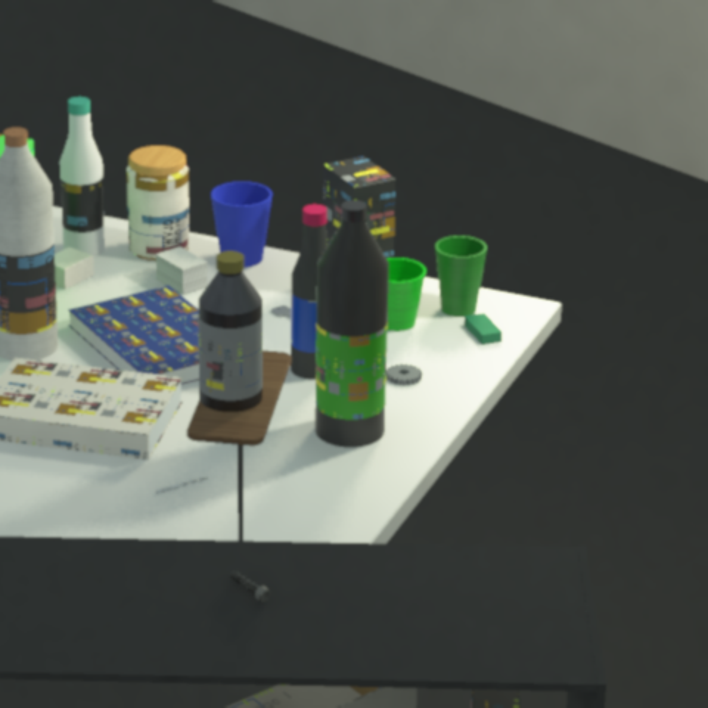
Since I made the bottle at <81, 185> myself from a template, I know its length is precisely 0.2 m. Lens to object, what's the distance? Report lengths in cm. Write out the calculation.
Real span: about 20.0 cm (from the question)
Edge pixels: (79, 97), (83, 251)
Apparent span = sqrt((83 - 79)^2 + (251 - 97)^2) = 154 px
Focal length: about 2560 px
Distance = focal length * real span / apparent span = 2560 * 20.0 / 154 = 332.5 cm
